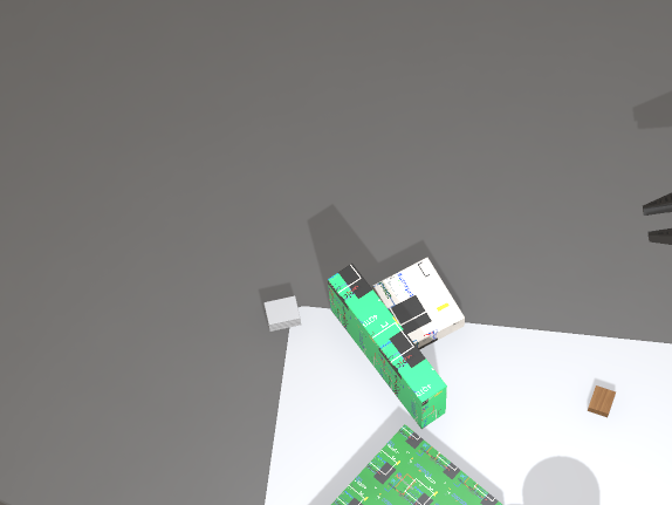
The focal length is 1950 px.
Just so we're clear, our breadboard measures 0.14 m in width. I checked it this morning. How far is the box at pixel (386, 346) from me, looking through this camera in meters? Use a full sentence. The box at pixel (386, 346) has a depth from the camera of 2.15 m.
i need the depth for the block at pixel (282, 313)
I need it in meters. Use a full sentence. The range from the camera to the block at pixel (282, 313) is 2.24 m.
